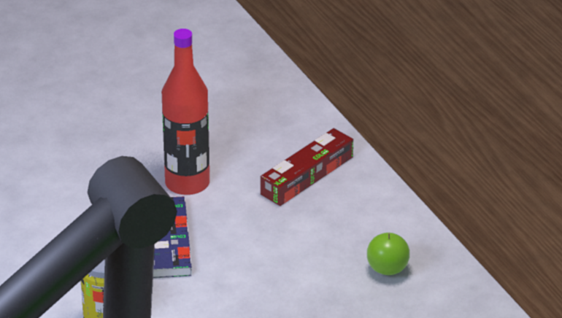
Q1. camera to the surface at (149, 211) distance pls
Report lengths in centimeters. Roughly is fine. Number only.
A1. 289

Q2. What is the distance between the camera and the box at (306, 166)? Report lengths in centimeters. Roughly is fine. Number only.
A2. 361

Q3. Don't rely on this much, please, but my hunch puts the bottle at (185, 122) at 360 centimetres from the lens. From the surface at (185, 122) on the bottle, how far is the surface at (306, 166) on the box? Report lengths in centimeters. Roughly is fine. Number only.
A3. 23

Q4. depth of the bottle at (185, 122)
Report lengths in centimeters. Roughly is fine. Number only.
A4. 353

